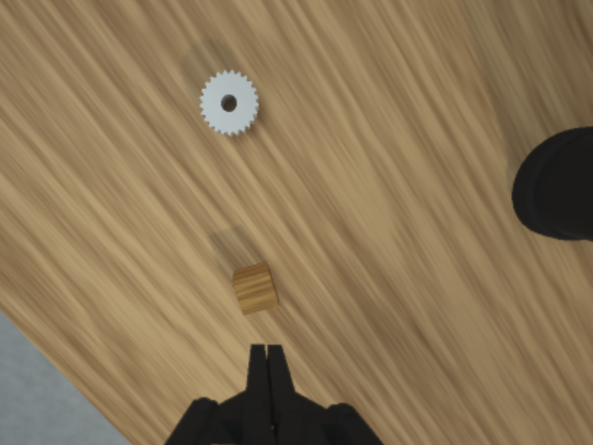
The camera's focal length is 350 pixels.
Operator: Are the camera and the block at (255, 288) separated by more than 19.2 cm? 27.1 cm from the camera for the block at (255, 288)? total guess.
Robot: yep
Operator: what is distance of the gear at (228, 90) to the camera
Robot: That's 28 cm.
